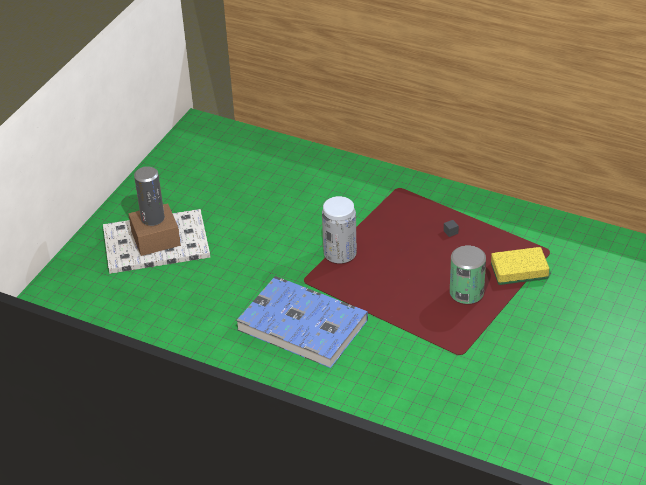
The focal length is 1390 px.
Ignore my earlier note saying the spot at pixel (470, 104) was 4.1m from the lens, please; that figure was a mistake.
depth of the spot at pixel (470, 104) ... 3.5m
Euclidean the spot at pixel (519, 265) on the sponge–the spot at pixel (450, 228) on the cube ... 0.2m
